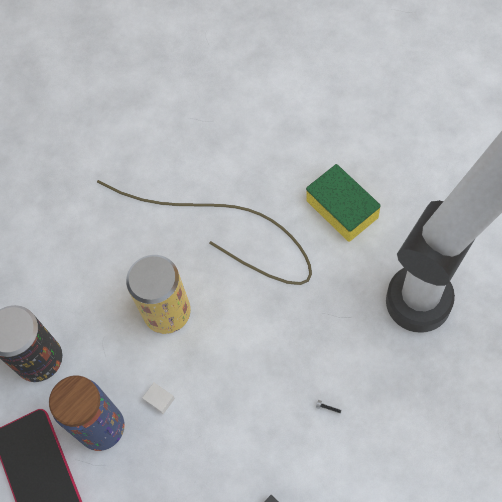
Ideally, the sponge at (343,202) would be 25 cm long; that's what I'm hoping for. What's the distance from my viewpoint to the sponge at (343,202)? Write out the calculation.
True size ~ 9.7 cm
Endpoints: (318, 178), (367, 226)
Apparent size = sqrt((367 - 318)**2 + (226 - 178)**2) = 69 px
Focal length ~ 840 px
Depth = focal length * true size / apparent size = 840 * 9.7 / 69 = 118.1 cm
